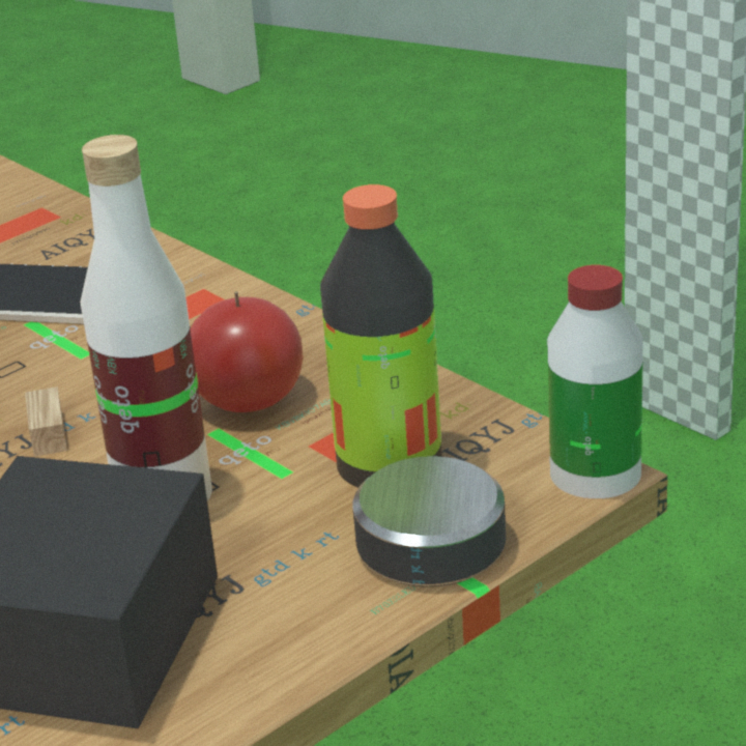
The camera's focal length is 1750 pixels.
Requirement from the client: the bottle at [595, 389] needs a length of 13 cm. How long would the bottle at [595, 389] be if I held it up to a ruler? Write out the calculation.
Distance ≈ 100.1 cm
Edge pixels: (595, 265), (595, 497)
Apparent size = 497 - 265 = 232 px
True size = distance * apparent size / focal length = 100.1 * 232 / 1750 = 13.3 cm
